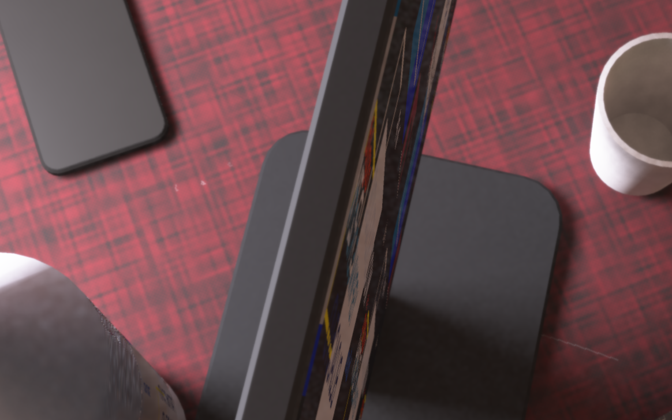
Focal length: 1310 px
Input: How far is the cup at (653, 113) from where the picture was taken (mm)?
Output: around 738 mm
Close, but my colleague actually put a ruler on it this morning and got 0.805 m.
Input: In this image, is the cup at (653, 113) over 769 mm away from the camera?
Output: yes
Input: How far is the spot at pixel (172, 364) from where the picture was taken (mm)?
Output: around 775 mm
